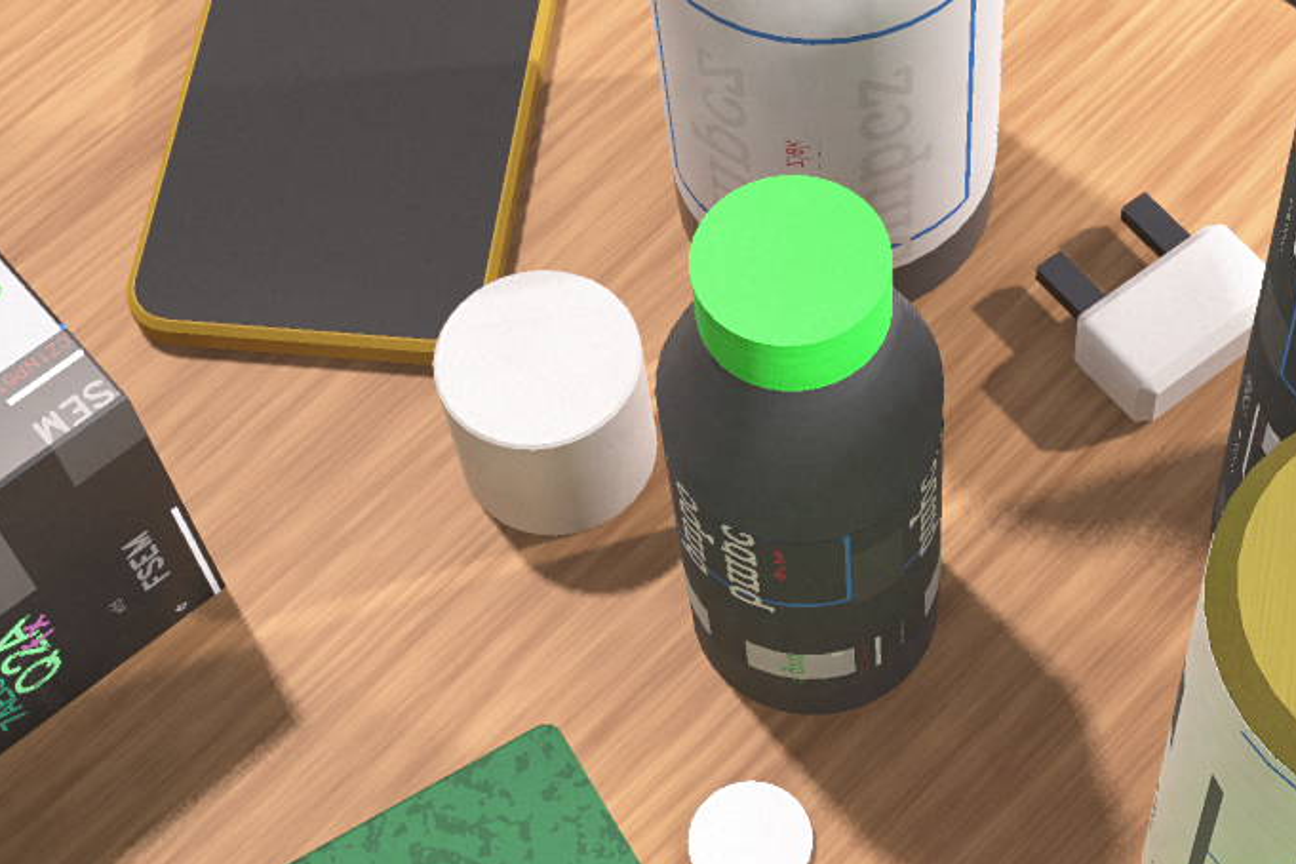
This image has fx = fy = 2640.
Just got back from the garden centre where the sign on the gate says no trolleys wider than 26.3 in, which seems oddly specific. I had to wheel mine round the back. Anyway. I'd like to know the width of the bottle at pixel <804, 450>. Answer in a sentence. I'd put it at 1.8 in.
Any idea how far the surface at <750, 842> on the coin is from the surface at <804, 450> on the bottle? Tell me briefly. Around 3.8 in.
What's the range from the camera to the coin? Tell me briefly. 18.4 in or so.
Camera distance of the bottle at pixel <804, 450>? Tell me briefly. About 15.9 in.
